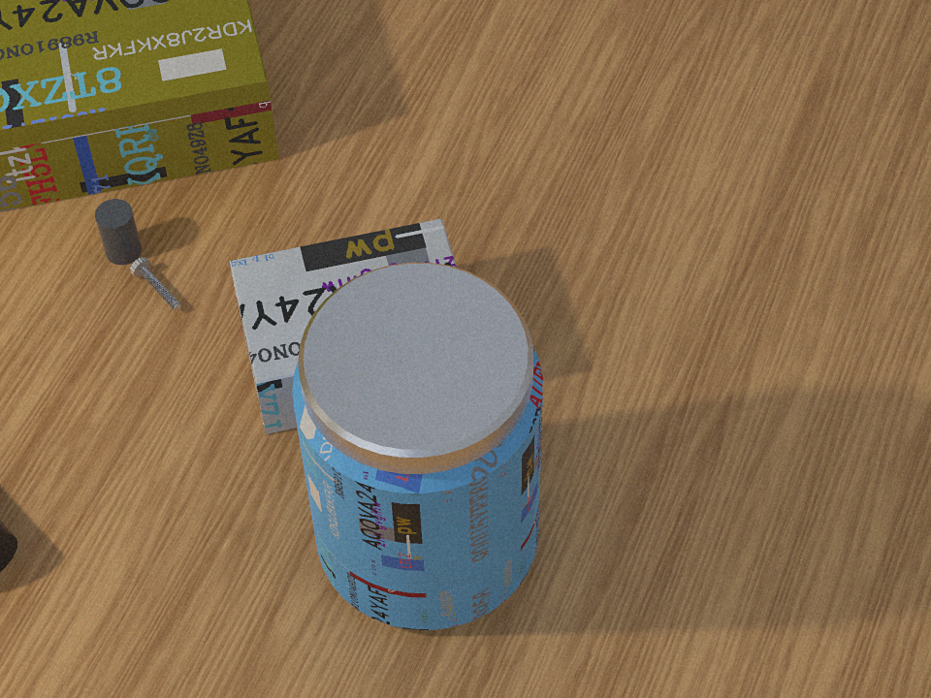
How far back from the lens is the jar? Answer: 66.2 cm.
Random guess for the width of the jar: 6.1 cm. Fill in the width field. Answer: 8.6 cm.
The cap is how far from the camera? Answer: 85.2 cm.
